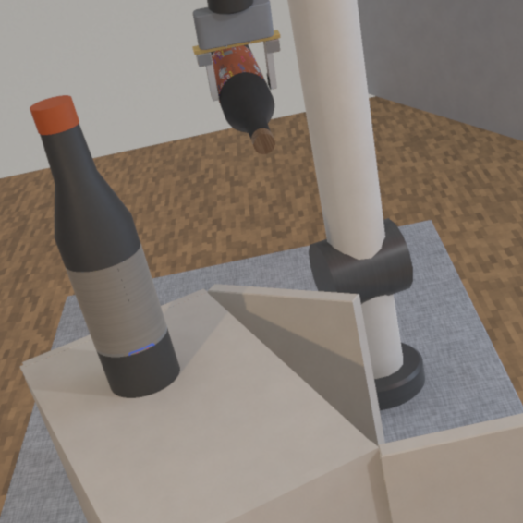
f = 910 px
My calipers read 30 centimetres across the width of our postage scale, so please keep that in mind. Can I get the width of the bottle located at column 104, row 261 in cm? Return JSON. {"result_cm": 5.8}
